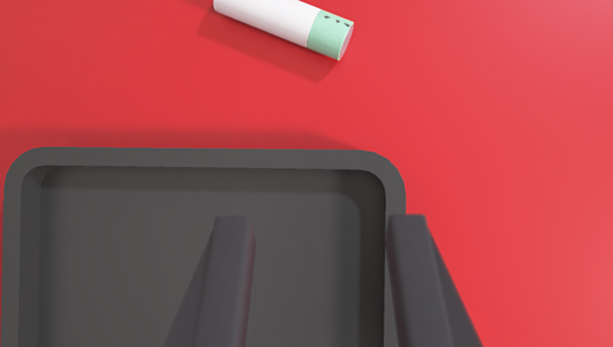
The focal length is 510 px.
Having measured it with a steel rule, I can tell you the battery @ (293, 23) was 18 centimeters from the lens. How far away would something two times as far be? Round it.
36 centimeters
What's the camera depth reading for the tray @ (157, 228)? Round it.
~20 centimeters
